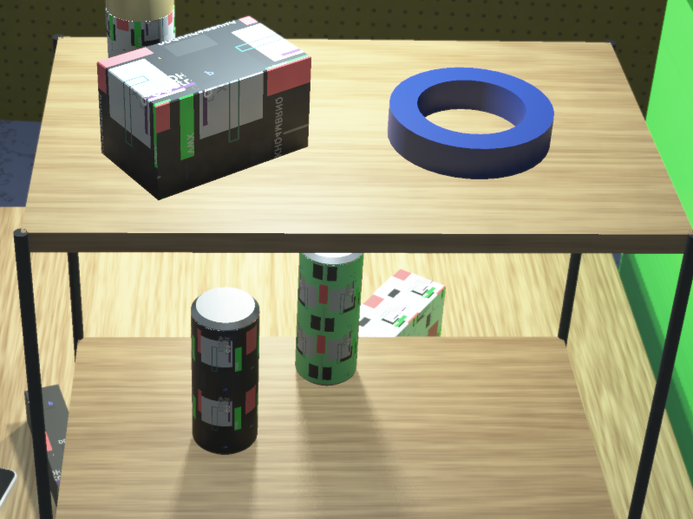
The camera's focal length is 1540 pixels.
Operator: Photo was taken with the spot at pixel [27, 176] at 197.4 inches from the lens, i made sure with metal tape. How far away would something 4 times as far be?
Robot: 789.6 inches
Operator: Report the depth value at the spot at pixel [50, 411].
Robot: 88 inches
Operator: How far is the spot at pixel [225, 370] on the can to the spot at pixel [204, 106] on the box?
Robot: 14.1 inches
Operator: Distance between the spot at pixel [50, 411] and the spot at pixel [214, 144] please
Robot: 39 inches
